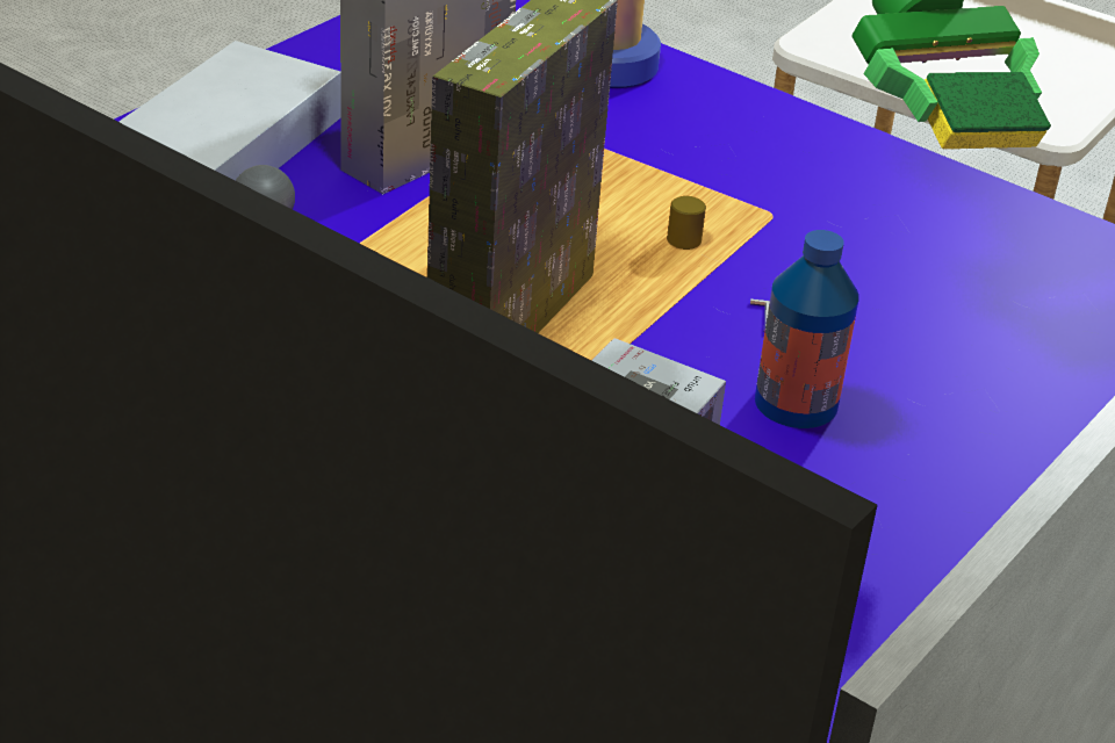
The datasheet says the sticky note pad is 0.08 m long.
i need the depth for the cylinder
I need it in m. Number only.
1.71

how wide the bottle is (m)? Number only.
0.07

